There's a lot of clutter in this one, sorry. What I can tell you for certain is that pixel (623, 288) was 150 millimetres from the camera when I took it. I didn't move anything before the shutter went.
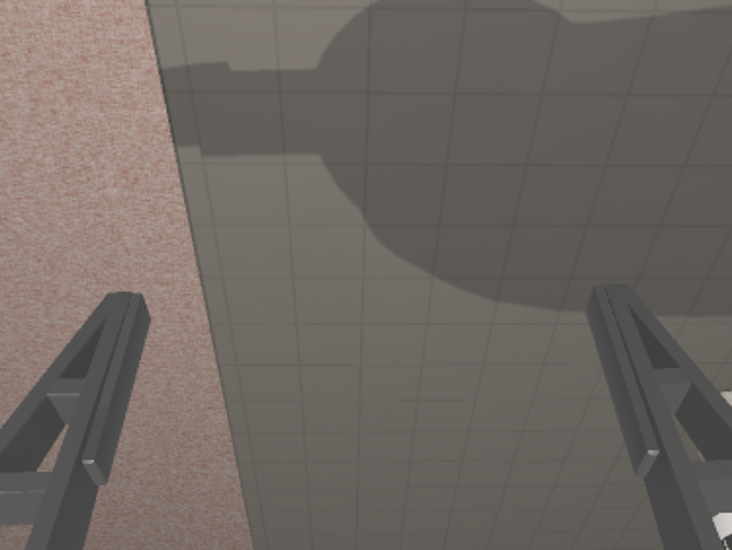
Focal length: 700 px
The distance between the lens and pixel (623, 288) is 150 millimetres.
